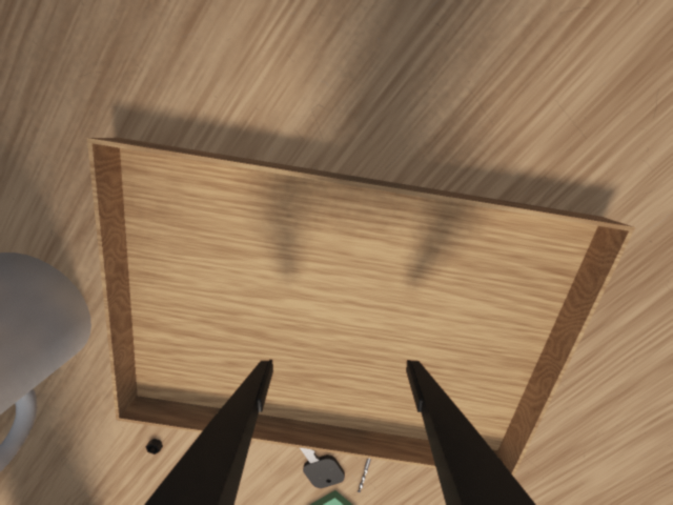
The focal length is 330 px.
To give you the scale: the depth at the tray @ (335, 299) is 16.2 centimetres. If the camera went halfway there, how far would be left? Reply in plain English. That comes to 8.1 centimetres.
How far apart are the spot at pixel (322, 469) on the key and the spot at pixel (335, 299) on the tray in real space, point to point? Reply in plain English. 11.9 centimetres
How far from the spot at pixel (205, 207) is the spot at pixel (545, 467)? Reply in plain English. It comes to 24.5 centimetres.
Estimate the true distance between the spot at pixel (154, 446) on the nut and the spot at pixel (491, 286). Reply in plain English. Straight line: 22.2 centimetres.
